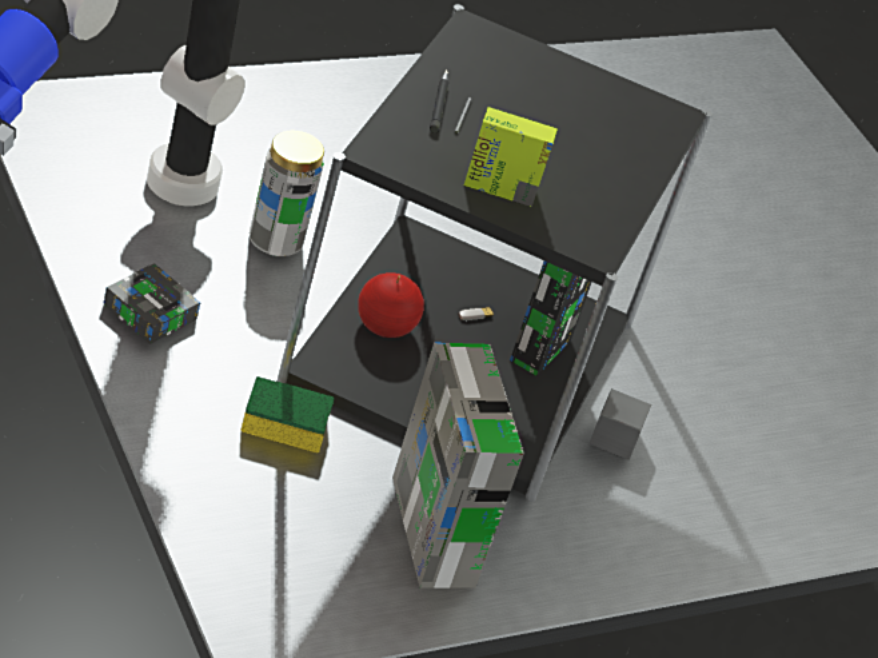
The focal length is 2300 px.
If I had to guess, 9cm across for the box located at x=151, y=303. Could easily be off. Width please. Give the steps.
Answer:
Depth ≈ 262.8 cm
Endpoints: (122, 278), (180, 327)
Apparent size = √((180 − 122)² + (327 − 278)²) = 76 px
Real size = depth × apparent size ÷ focal length = 262.8 × 76 ÷ 2300 = 8.7 cm
